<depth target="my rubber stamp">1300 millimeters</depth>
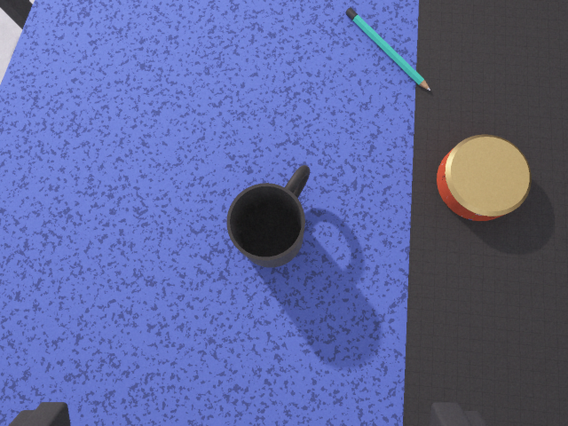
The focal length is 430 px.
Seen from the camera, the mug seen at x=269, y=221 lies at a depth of 454 millimeters.
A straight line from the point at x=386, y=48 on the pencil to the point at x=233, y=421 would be 427 millimeters long.
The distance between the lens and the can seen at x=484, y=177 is 425 millimeters.
